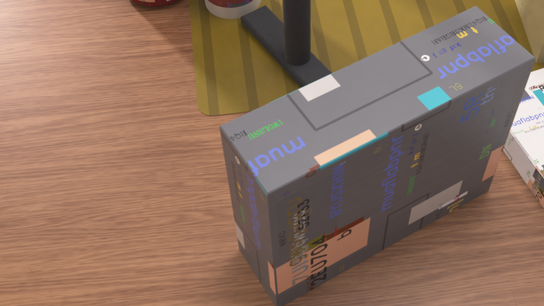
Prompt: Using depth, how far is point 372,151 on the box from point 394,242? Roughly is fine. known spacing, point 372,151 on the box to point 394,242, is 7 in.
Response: From what you told me, 7 in.

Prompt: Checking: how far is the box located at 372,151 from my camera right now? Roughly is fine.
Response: That's 21 in.

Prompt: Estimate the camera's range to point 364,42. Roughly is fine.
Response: That's 34 in.

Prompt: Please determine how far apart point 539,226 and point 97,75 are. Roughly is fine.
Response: It comes to 20 in.

